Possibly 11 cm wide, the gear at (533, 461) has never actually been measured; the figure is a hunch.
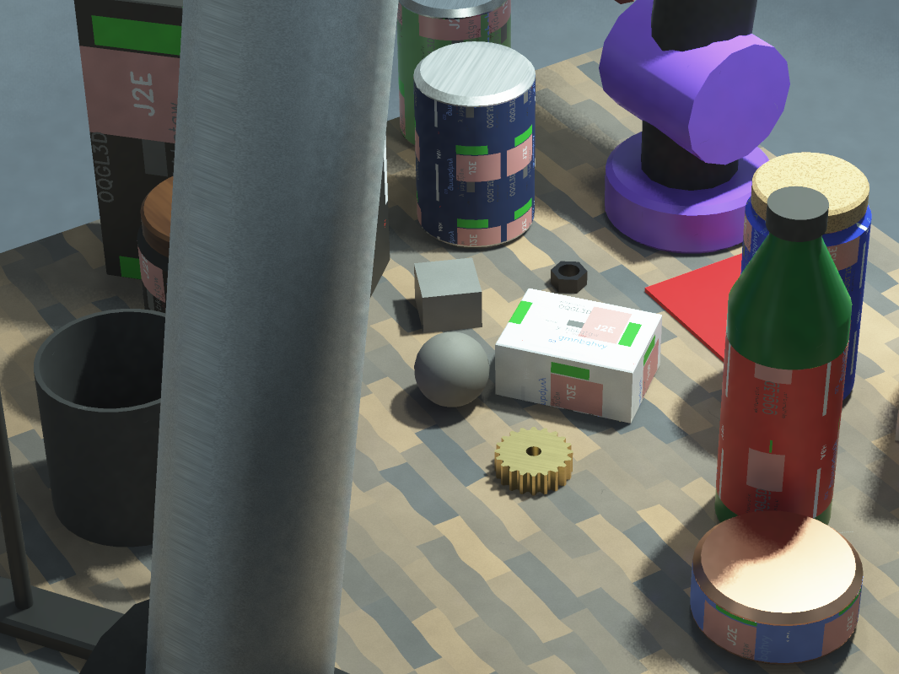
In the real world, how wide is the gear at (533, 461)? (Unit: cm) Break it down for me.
Depth ≈ 133.7 cm
Edge pixels: (494, 461), (572, 461)
Size in the image = 572 - 494 = 78 px
Focal length ≈ 2450 px
Actual size = depth × size in the image / focal length = 133.7 × 78 / 2450 = 4.3 cm
